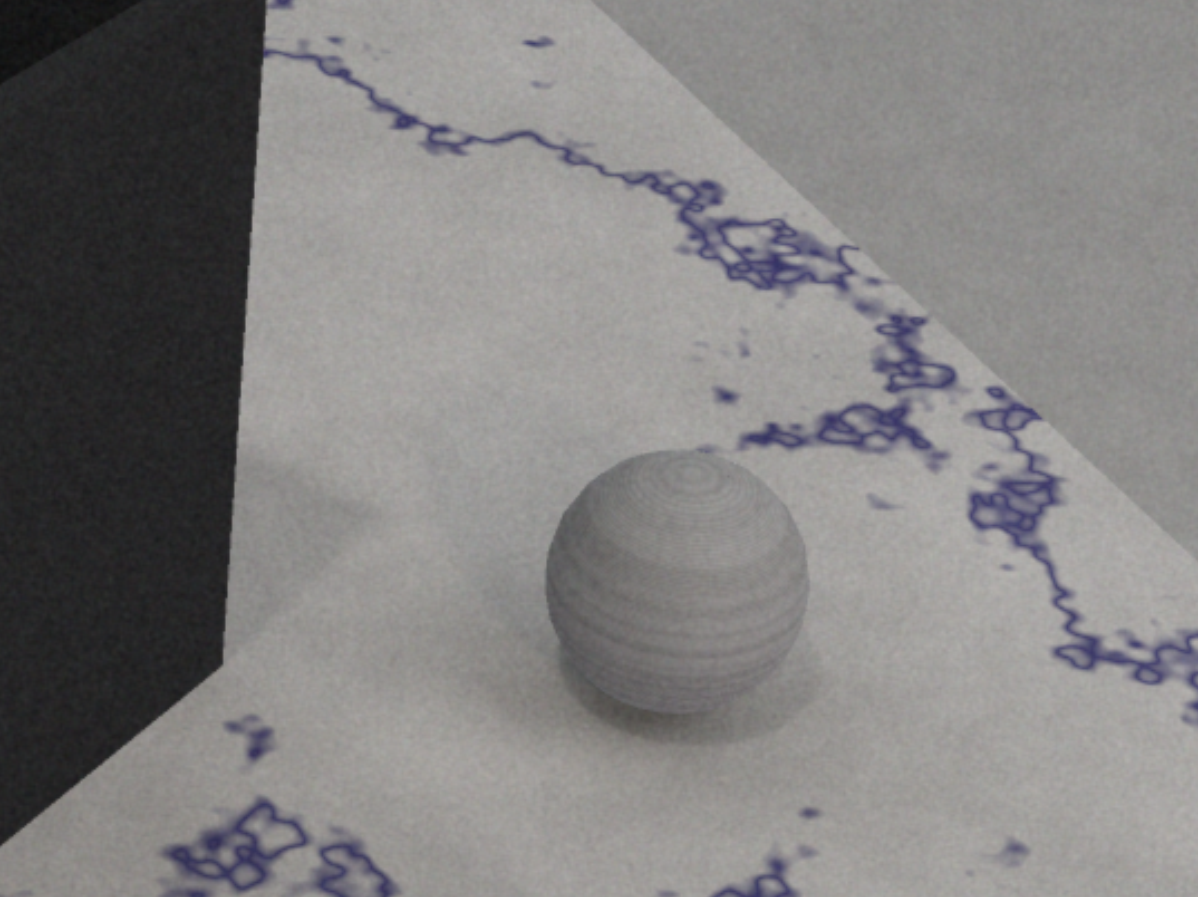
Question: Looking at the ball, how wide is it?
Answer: 1.5 in.

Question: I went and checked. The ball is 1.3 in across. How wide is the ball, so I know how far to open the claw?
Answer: 1.3 in.

